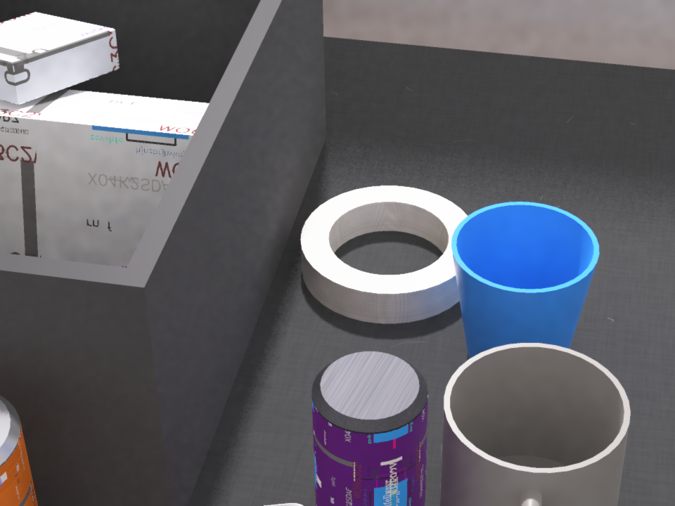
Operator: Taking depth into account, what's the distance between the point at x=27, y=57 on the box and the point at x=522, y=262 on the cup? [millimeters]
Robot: 325
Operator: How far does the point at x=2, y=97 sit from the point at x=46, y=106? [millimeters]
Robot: 28
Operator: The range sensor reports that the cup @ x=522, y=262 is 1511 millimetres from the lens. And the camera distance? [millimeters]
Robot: 1511
